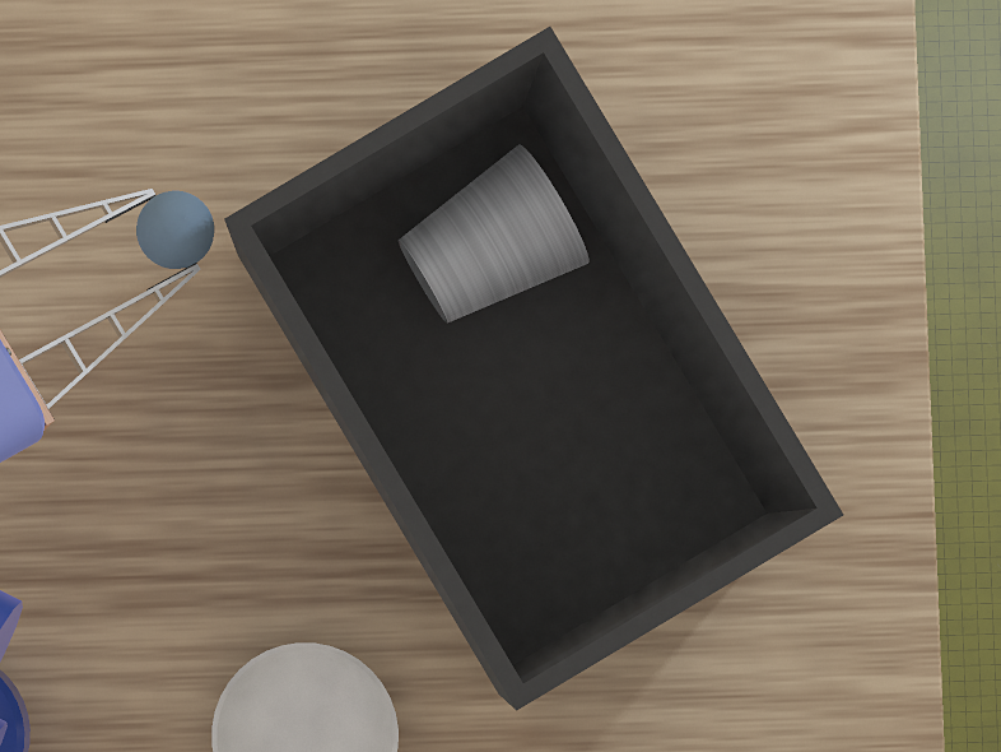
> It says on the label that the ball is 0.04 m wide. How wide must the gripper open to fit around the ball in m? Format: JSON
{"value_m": 0.04}
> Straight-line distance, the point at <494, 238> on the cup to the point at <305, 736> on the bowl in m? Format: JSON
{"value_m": 0.3}
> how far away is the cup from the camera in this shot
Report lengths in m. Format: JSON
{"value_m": 1.44}
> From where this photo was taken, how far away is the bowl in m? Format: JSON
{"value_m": 1.5}
